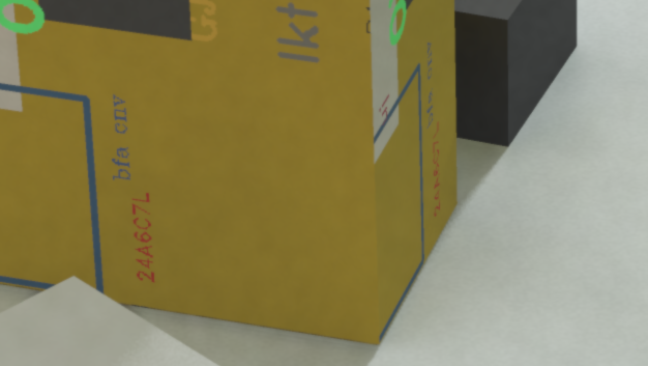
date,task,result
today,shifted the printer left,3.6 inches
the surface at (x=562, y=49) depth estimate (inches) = 24
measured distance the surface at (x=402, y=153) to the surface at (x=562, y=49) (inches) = 2.9
